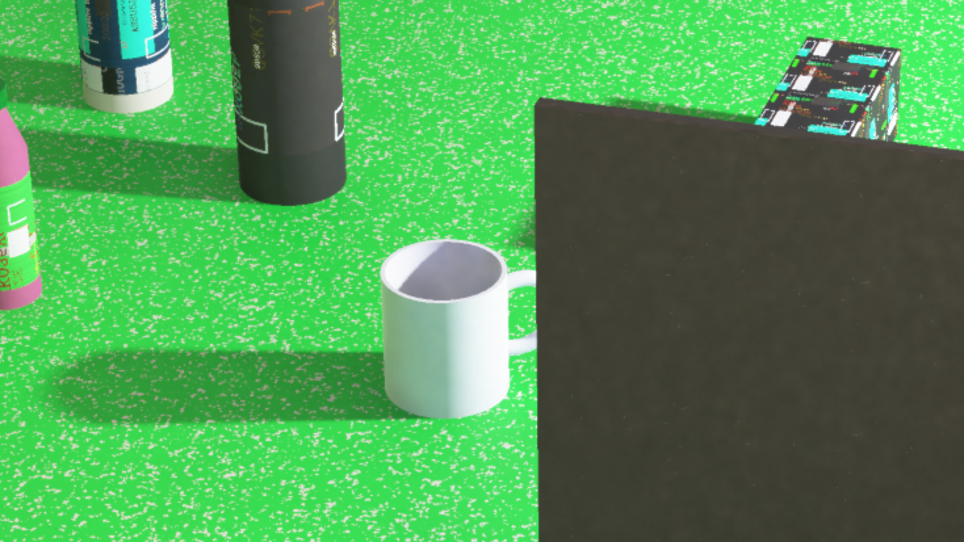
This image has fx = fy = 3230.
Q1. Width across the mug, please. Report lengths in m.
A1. approx. 0.08 m

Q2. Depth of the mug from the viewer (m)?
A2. approx. 1.98 m

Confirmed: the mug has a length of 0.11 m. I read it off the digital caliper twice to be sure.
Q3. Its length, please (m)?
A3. 0.11 m

